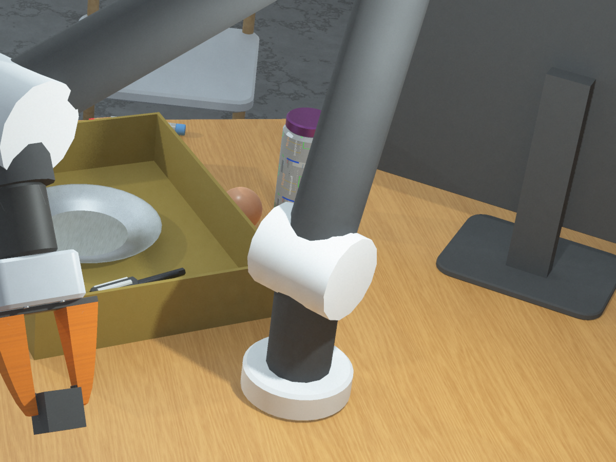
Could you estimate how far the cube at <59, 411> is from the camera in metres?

1.29m

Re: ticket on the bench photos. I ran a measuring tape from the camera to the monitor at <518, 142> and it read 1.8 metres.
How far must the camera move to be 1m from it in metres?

0.8m

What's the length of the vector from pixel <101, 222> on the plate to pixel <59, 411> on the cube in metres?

0.61m

